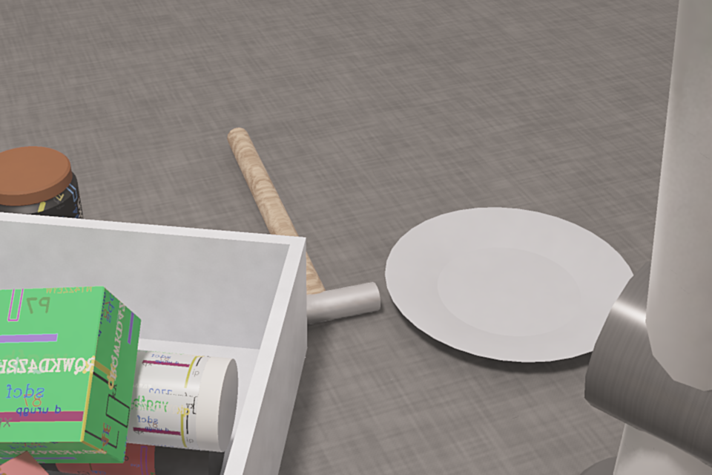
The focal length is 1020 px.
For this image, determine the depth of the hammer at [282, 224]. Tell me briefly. Seen from the camera, the hammer at [282, 224] lies at a depth of 1019 mm.
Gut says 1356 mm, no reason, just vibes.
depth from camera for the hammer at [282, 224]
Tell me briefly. The hammer at [282, 224] is at a depth of 1019 mm.
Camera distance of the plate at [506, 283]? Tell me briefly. The plate at [506, 283] has a depth from the camera of 983 mm.
